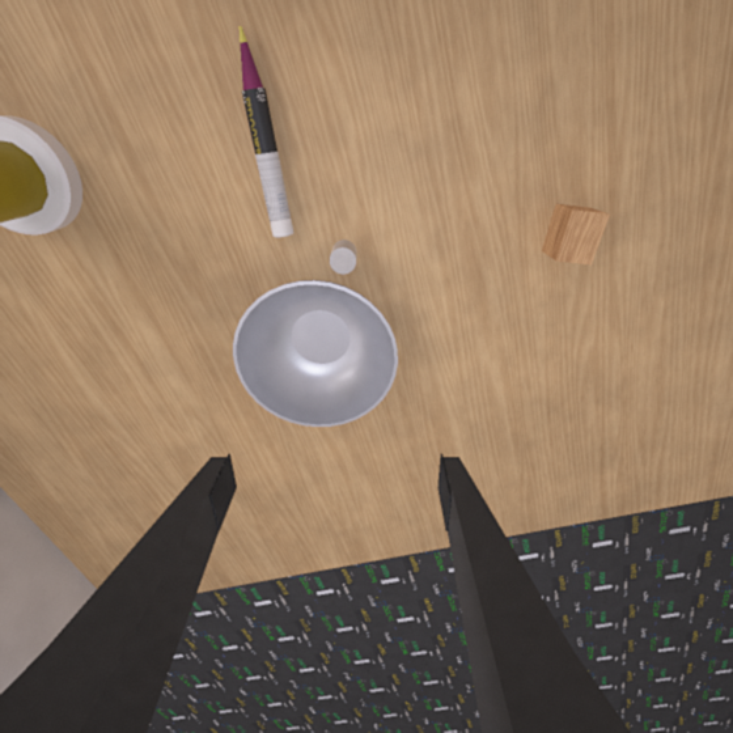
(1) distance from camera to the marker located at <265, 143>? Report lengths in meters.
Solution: 0.333m
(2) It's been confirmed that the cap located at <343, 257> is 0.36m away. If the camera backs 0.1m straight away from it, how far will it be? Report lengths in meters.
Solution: 0.46m
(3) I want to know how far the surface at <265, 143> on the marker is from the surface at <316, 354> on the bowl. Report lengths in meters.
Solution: 0.194m
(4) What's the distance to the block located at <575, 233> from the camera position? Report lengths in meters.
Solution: 0.347m
